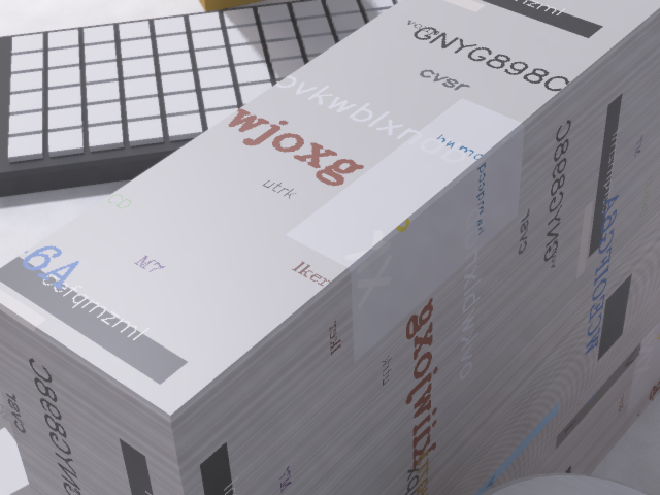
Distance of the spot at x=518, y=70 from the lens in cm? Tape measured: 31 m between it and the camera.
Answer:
Roughly 30.9 cm. The 31 m figure must have the wrong number or unit.
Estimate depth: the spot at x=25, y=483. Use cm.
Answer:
43.8 cm.
